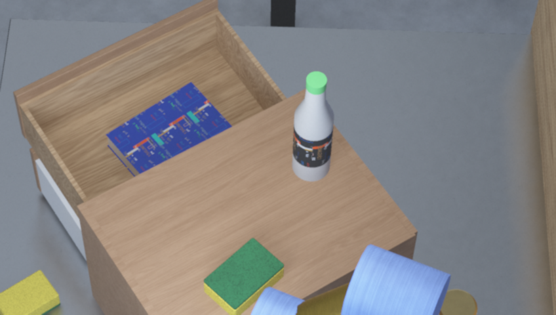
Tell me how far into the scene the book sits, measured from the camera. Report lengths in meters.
2.63
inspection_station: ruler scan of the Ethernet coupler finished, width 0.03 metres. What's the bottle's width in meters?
0.06
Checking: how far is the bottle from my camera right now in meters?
2.34
